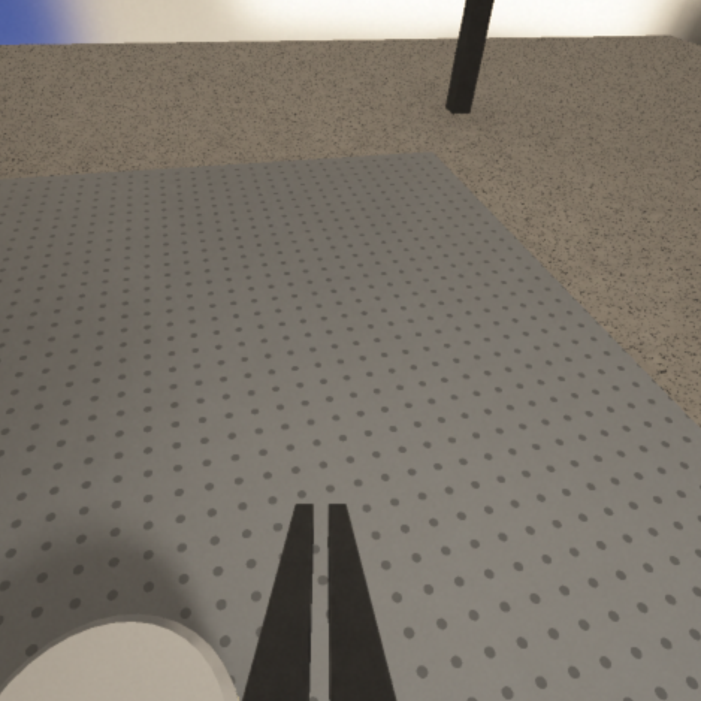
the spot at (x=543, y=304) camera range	38.2 cm
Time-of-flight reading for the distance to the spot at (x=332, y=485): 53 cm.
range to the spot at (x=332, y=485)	53 cm
